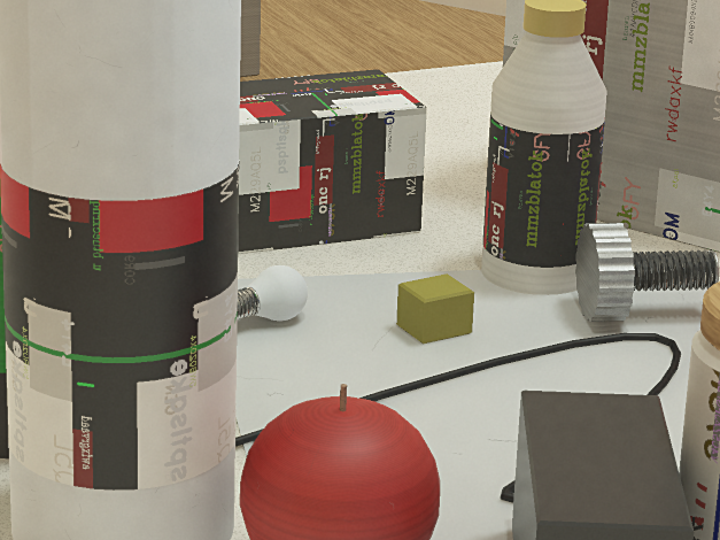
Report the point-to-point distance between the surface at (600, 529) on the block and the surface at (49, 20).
0.256m
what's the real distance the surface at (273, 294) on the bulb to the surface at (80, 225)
0.269m
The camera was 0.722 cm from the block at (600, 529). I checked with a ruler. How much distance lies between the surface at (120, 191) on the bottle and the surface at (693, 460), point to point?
0.235m
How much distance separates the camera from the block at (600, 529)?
About 0.722m, going by the photo. Is 0.722 cm a typo?
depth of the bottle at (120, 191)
0.734m
